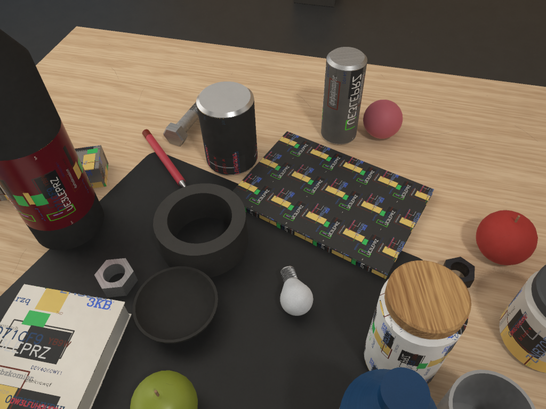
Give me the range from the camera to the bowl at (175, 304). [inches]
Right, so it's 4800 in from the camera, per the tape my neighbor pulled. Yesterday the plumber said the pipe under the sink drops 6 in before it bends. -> Roughly 20.6 in. The 4800 in figure must have the wrong number or unit.
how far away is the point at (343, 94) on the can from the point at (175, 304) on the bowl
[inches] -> 13.5 in
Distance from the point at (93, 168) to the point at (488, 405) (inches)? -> 20.9 in
